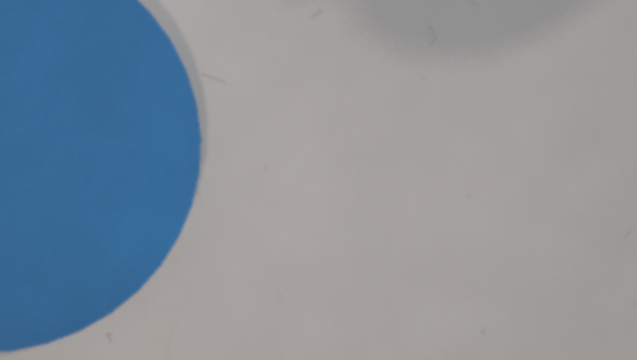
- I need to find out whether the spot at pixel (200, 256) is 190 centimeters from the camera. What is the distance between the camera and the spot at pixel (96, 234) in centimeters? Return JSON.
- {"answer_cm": 20.6}
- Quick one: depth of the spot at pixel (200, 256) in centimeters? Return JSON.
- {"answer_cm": 22}
